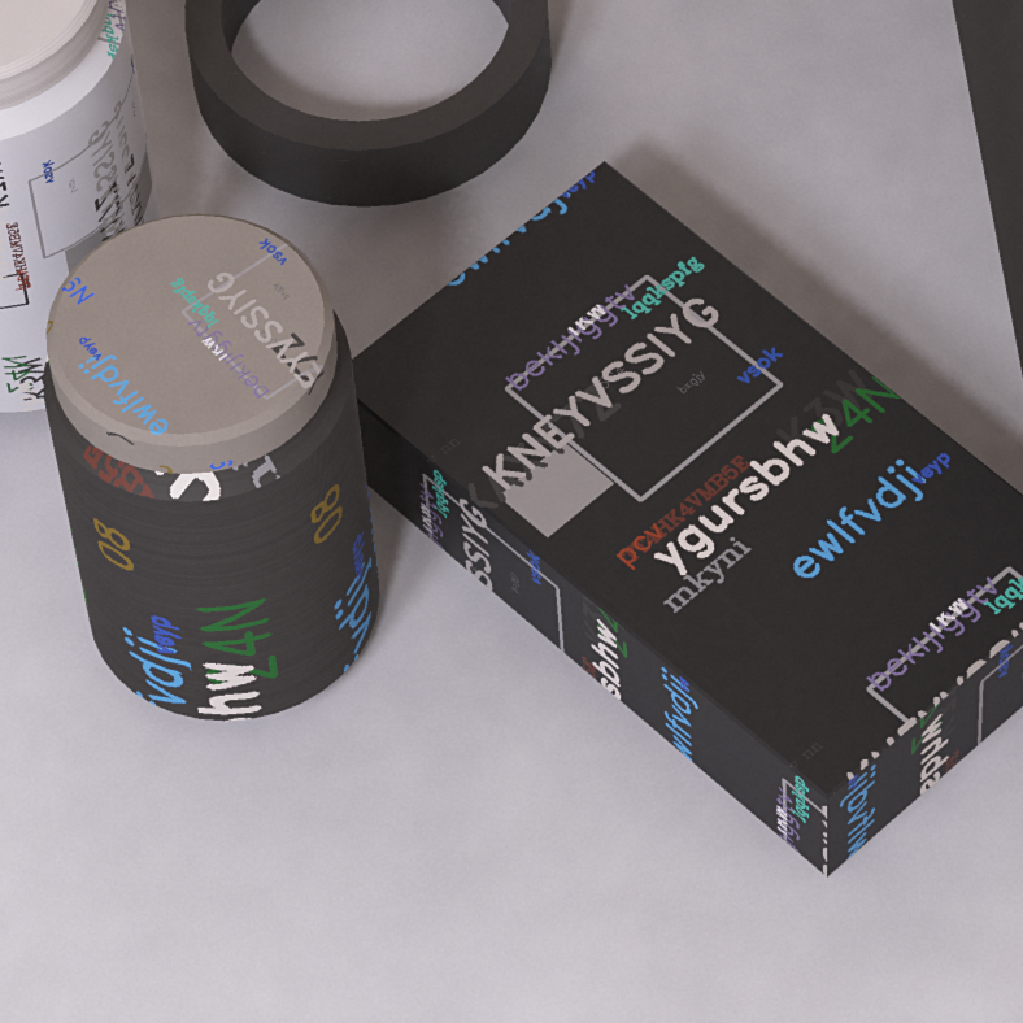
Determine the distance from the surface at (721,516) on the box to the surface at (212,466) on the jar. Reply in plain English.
I'd say 14 cm.
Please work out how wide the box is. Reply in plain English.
It's about 10 cm across.
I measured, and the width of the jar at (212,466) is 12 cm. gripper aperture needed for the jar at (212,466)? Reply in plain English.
It's 12 cm.
